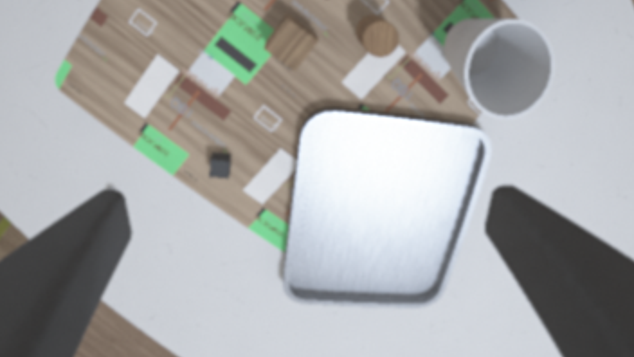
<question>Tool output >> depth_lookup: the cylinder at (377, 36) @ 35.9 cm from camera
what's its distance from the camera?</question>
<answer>35.9 cm</answer>
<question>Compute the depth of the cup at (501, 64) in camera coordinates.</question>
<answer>39.9 cm</answer>
